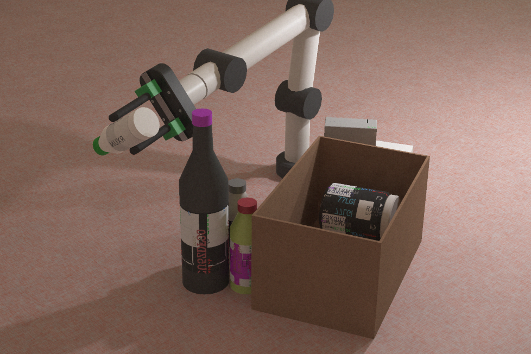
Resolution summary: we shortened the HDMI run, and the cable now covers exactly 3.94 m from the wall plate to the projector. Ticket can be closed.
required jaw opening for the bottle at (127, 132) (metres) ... 0.04
